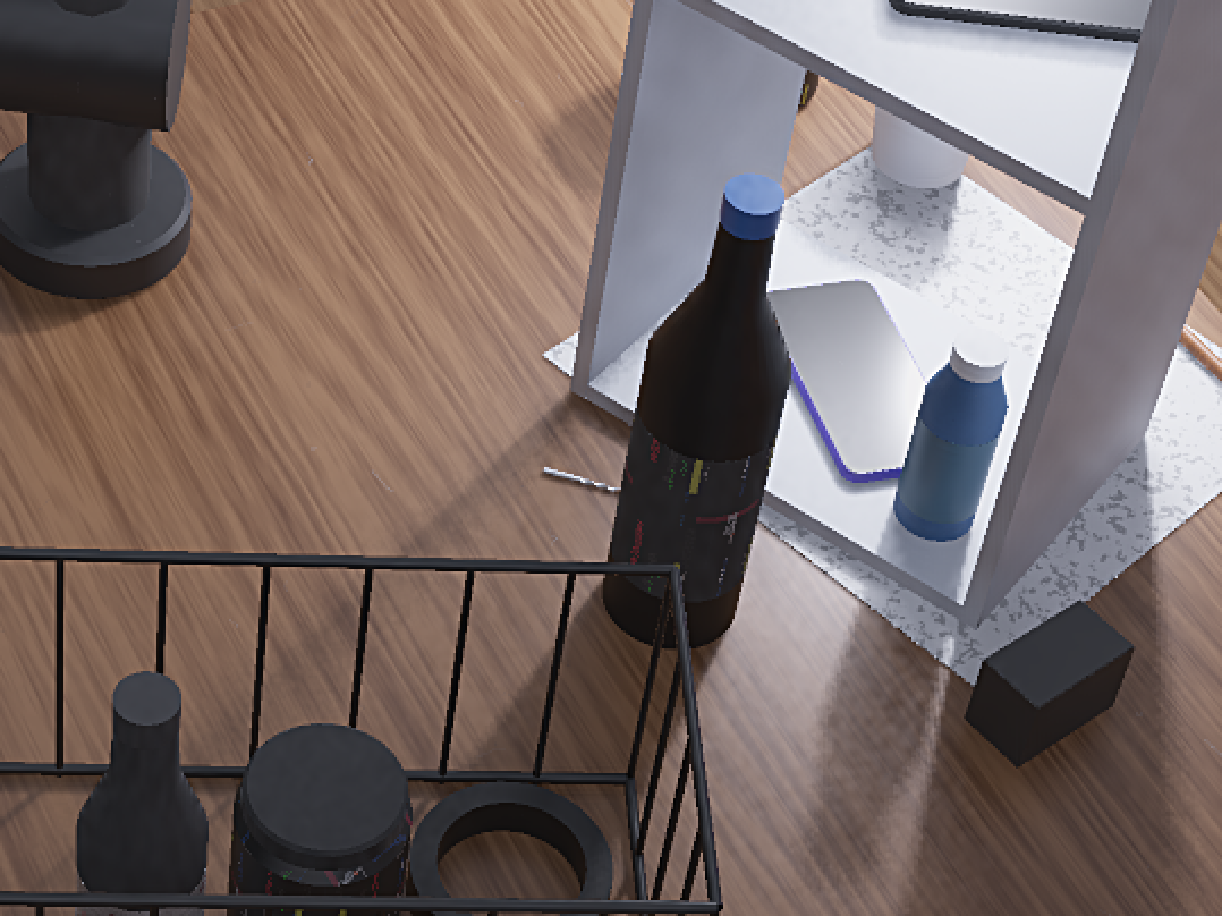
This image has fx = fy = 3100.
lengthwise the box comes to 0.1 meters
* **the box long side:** 0.1 meters
